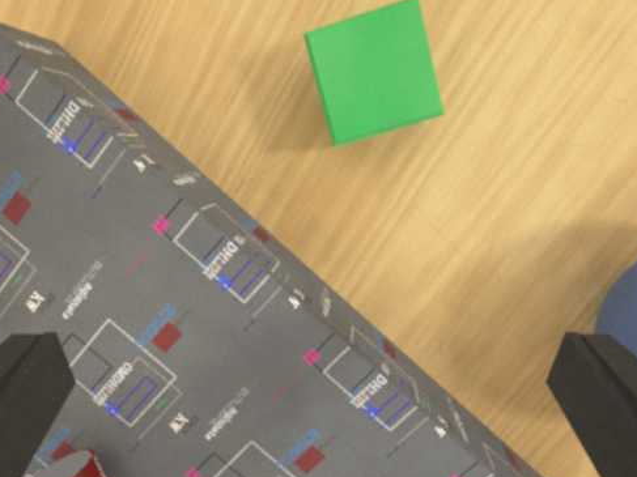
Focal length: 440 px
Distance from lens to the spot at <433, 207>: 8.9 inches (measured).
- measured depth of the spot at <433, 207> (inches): 8.9
